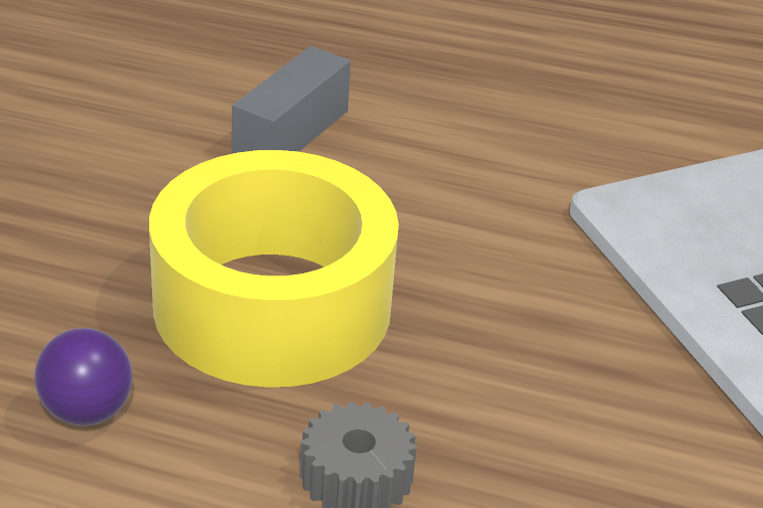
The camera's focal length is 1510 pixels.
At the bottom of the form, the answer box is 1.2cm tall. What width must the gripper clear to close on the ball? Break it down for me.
Depth ≈ 60.4 cm
Edges: (34, 376), (131, 376)
Apparent span = 131 − 34 = 97 px
Real span = depth × apparent span / focal length = 60.4 × 97 / 1510 = 3.9 cm
